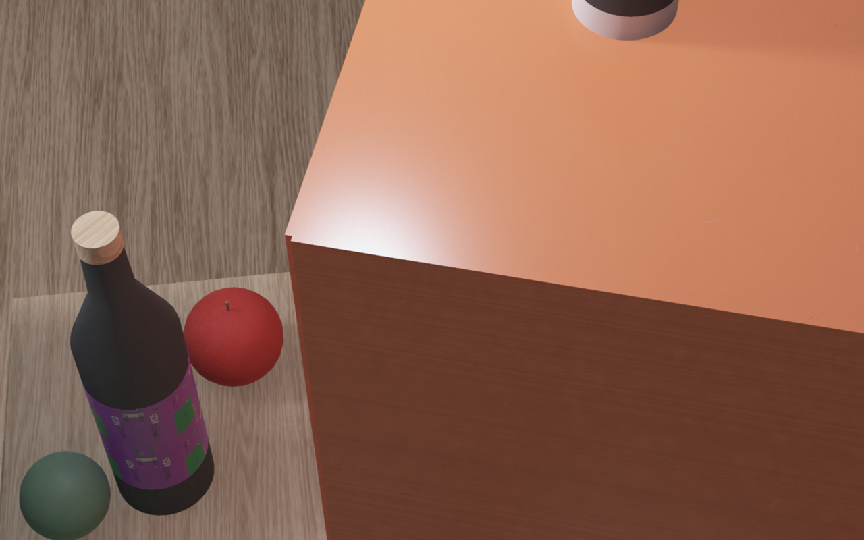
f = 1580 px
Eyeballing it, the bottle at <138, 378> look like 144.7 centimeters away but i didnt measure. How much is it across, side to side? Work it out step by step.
Depth ≈ 107.9 cm
Opposite edges: (81, 380), (186, 345)
Size in the image = √((186 − 81)² + (380 − 345)²) = 111 px
Actual size = depth × size in the image ÷ focal length = 107.9 × 111 ÷ 1580 = 7.6 cm
